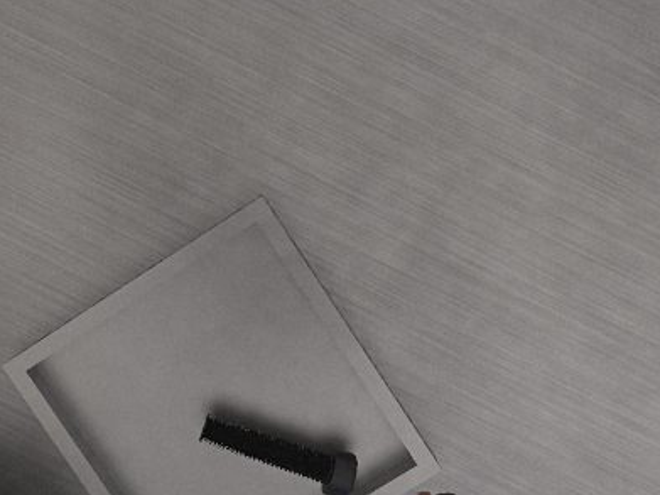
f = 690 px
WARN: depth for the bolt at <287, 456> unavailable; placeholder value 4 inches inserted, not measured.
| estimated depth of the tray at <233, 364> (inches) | 10 |
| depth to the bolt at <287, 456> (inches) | 9 |
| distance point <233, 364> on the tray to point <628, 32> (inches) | 7 |
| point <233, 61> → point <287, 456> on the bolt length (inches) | 5 |
